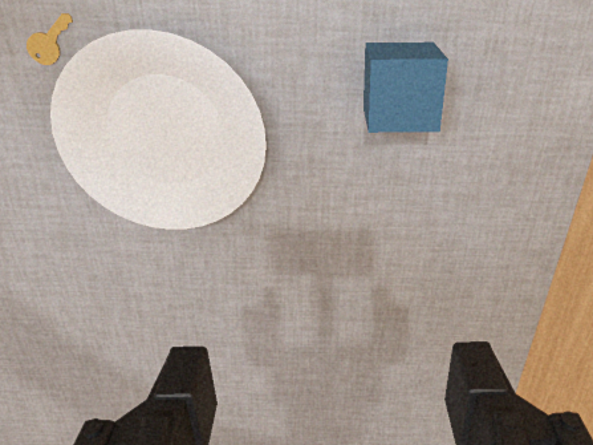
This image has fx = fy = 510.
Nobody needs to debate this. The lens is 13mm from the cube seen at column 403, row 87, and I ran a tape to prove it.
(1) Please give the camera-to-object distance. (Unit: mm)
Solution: About 349mm, going by the photo. Is 13mm a typo?
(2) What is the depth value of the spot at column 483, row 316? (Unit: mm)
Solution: 520mm
